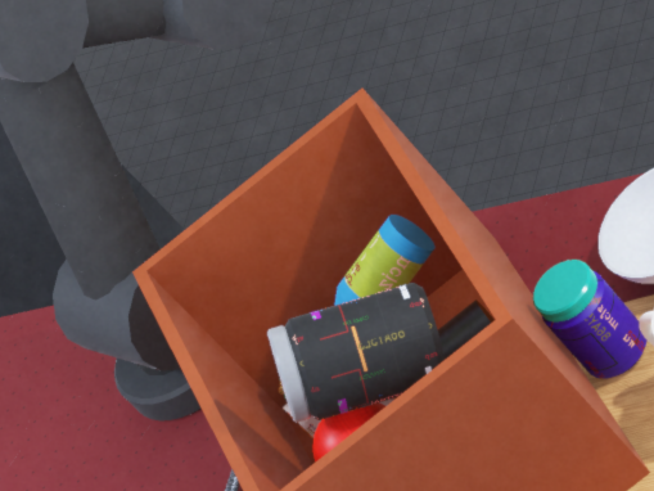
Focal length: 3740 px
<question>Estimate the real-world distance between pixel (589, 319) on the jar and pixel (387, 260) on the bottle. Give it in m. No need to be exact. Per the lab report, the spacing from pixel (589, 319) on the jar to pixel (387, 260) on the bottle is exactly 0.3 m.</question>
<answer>It's 0.3 m.</answer>
